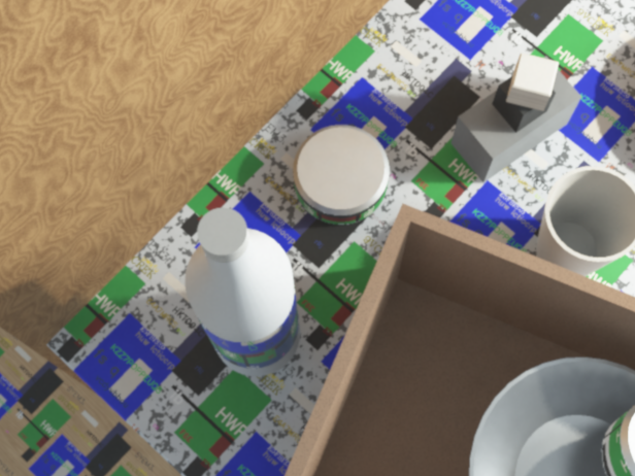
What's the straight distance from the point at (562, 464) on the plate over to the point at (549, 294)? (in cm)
I get 12.8cm.

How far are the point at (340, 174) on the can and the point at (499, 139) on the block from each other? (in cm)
Around 14.1cm.

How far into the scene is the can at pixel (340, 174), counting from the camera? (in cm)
93.4cm, roughly.

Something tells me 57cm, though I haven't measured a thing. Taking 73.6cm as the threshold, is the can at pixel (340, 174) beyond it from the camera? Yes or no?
yes

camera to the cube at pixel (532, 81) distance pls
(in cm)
About 85.2cm from the camera.

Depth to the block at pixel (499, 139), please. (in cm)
Looks like 91.3cm.

